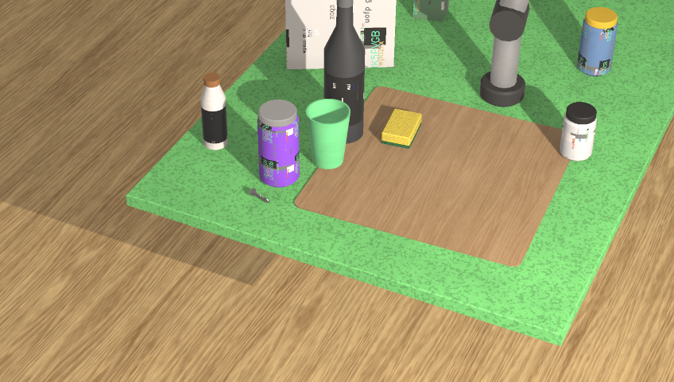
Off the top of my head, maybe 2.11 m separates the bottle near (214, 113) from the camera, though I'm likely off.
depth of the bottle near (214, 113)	2.49 m
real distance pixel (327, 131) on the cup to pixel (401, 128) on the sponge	0.19 m
